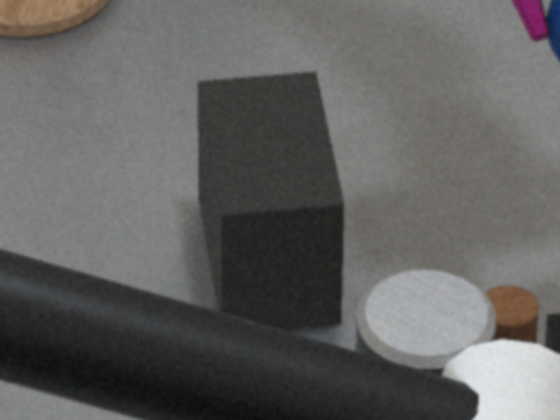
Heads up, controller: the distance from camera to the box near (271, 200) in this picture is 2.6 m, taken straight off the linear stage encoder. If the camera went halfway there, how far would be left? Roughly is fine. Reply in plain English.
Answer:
That would be 1.3 m.
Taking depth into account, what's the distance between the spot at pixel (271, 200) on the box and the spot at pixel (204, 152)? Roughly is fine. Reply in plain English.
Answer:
The segment joining the spot at pixel (271, 200) on the box and the spot at pixel (204, 152) has a length of 0.1 m.
